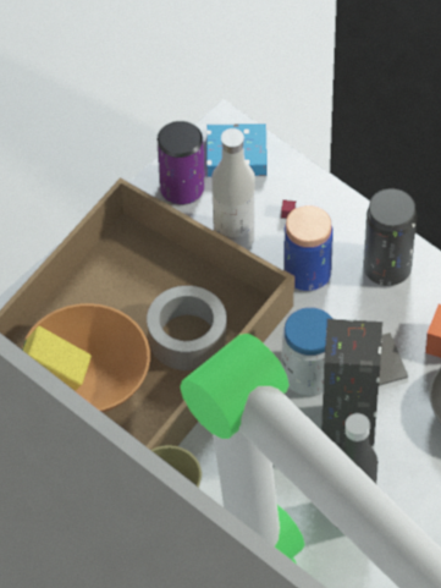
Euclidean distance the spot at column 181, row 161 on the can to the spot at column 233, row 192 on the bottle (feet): 0.4
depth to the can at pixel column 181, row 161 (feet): 11.6
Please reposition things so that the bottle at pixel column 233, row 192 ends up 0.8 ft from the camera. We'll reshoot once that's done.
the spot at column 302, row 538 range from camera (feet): 10.4
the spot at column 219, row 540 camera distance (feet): 8.9
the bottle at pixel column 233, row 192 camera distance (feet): 11.4
